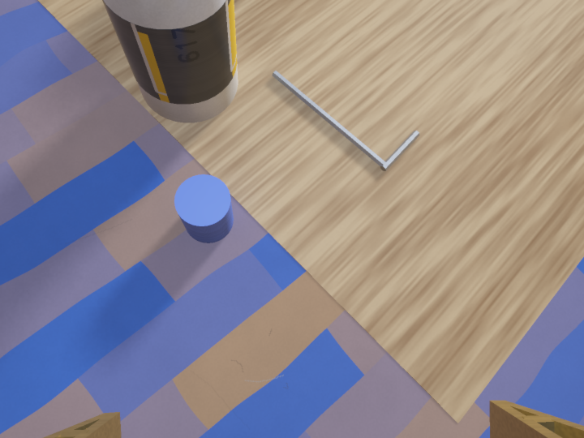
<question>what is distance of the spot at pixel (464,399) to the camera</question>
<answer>That's 16.5 cm.</answer>
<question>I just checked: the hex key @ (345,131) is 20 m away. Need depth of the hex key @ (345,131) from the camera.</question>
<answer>Roughly 19.5 cm. The 20 m figure must have the wrong number or unit.</answer>
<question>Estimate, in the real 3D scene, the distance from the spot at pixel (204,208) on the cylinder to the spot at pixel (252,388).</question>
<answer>My estimate is 7.1 cm.</answer>
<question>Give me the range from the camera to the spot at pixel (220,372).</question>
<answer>Roughly 16 cm from the viewpoint.</answer>
